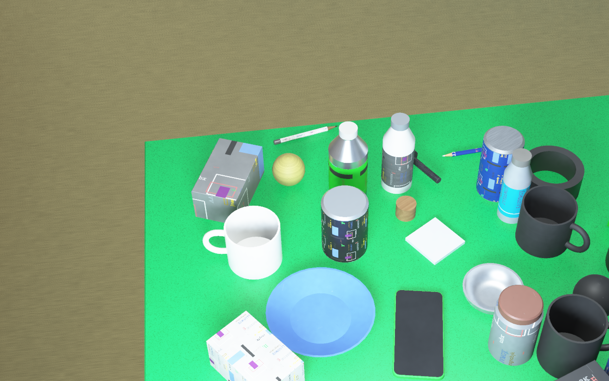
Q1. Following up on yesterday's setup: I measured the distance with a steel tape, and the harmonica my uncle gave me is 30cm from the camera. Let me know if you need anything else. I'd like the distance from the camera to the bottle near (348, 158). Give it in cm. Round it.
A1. I'd say 151cm.

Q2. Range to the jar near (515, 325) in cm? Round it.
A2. It's 130cm away.

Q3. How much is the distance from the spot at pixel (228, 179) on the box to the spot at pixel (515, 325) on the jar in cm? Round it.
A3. 53cm

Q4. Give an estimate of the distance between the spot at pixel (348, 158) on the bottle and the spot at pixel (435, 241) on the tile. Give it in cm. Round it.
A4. approx 19cm

